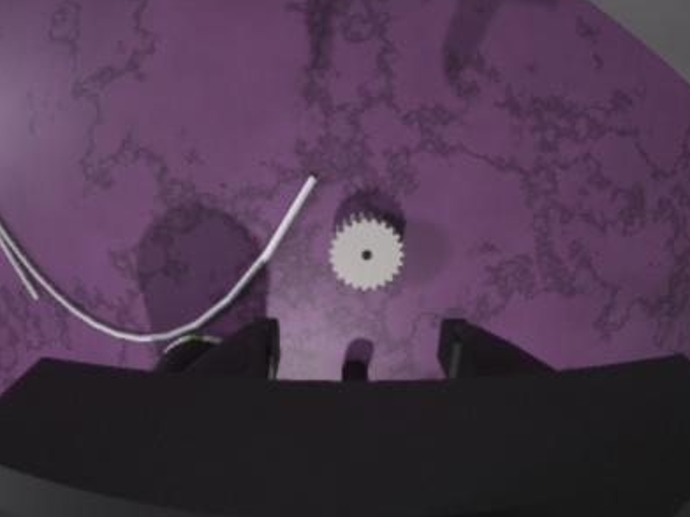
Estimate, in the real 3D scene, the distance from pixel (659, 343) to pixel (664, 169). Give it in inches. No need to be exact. about 6 inches
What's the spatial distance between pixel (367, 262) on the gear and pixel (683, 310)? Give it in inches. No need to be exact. about 11 inches
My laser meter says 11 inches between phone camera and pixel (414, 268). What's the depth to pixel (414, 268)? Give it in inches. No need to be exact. 11 inches
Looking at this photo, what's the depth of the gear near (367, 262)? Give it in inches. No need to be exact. about 10 inches
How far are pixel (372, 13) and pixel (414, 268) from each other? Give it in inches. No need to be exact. about 6 inches
